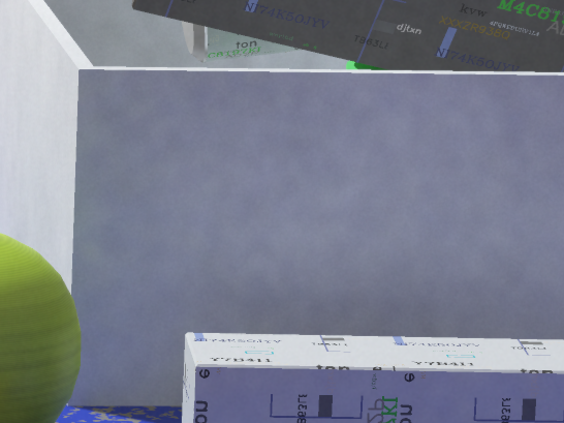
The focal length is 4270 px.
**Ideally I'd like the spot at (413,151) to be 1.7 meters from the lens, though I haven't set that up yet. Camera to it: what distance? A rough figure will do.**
1.5 meters

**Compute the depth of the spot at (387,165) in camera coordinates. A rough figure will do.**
1.5 meters

